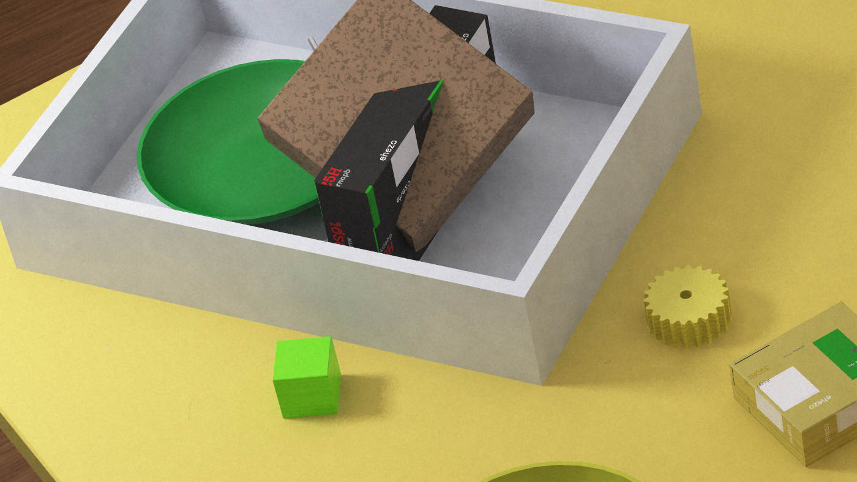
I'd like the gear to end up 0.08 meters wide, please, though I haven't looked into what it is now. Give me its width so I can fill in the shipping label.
0.05 meters.

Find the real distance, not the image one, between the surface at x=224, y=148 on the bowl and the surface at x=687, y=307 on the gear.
0.37 meters.

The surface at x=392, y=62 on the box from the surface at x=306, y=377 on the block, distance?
0.22 meters.

